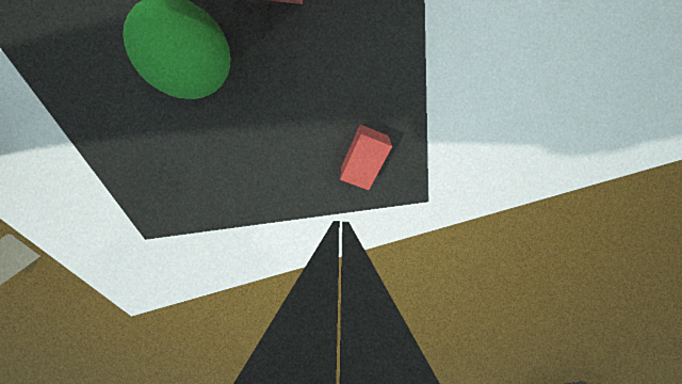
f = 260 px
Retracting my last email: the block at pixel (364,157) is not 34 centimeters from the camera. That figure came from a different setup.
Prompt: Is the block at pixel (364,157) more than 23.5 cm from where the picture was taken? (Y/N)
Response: N.

